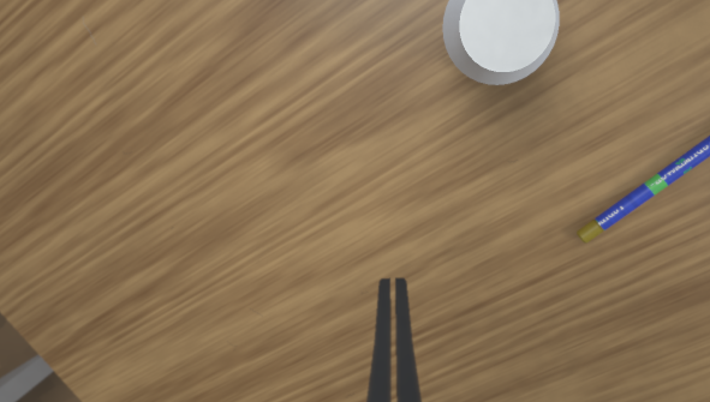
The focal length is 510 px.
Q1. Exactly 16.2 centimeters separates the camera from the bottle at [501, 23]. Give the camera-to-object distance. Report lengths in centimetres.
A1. 16.2

